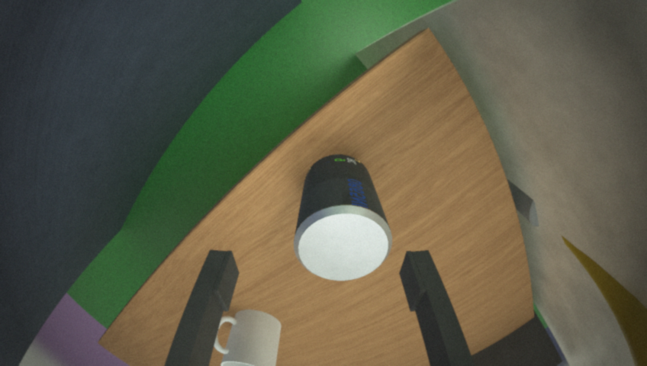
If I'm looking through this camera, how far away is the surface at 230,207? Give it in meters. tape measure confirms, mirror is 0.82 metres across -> The depth is 0.29 metres.
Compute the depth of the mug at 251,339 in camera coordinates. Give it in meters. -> Looks like 0.33 metres.
